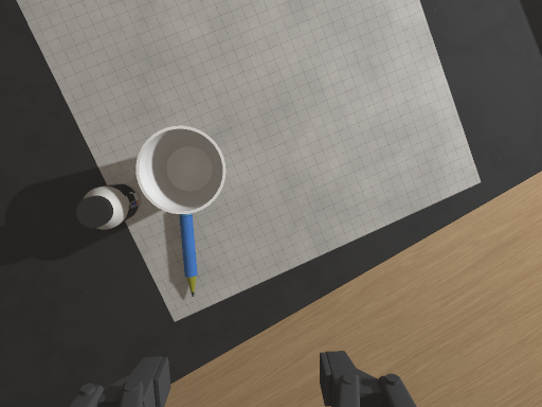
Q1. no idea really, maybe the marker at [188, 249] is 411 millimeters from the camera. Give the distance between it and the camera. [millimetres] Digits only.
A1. 472

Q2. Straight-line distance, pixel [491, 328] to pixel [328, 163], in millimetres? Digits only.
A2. 1086

